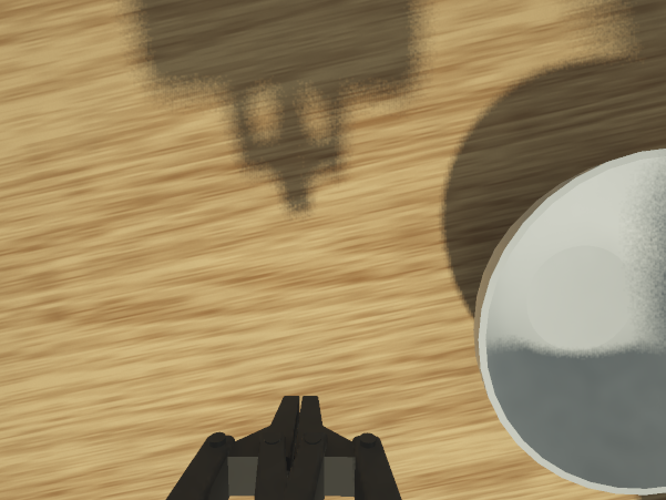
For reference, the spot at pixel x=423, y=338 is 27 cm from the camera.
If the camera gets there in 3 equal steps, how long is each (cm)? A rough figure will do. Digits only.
9

